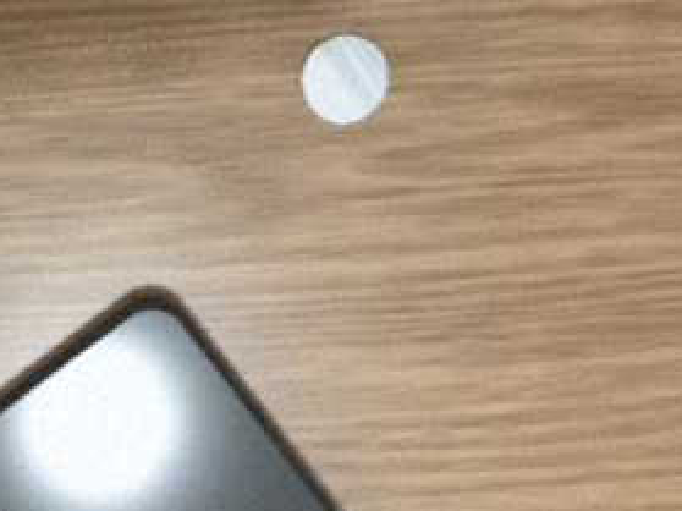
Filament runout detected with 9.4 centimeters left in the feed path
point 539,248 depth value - 32 centimeters.
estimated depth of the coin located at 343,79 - 30 centimeters.
